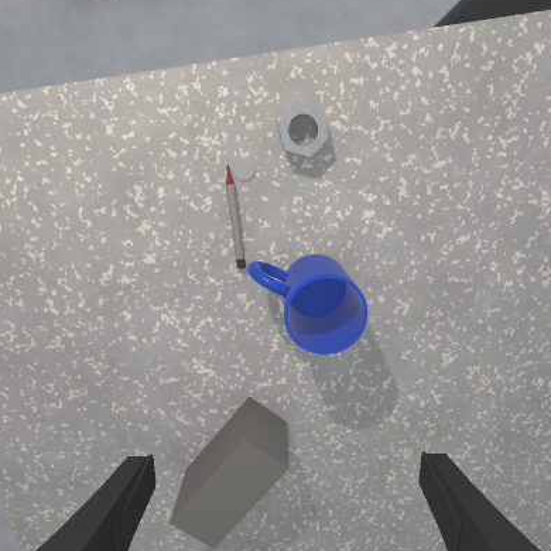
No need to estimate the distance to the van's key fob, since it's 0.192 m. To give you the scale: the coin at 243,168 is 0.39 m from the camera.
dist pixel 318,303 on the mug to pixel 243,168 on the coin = 0.141 m
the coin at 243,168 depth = 0.39 m
